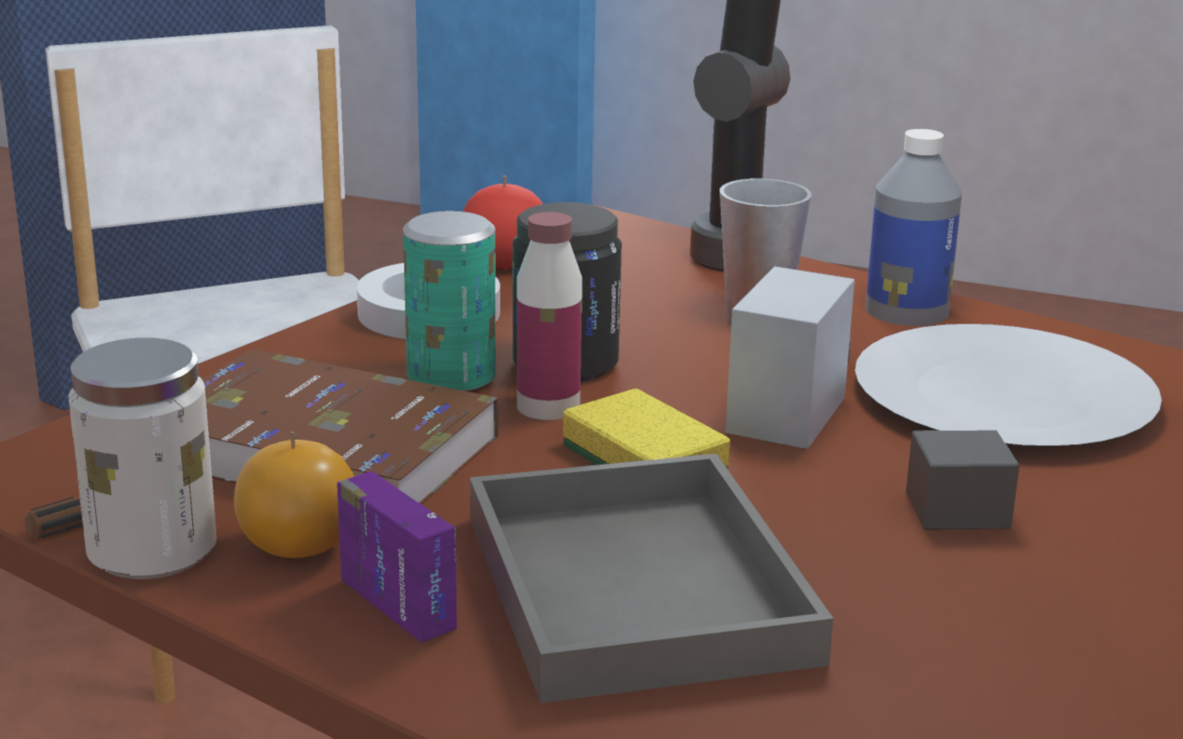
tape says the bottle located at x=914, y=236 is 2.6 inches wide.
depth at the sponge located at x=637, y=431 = 43.6 inches
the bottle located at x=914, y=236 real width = 2.6 inches
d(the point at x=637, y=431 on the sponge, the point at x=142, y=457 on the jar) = 12.8 inches
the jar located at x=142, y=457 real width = 2.9 inches
